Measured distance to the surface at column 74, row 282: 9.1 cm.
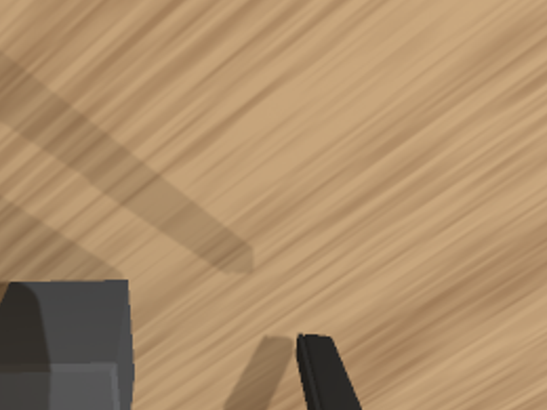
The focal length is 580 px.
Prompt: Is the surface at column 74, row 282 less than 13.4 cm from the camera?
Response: yes

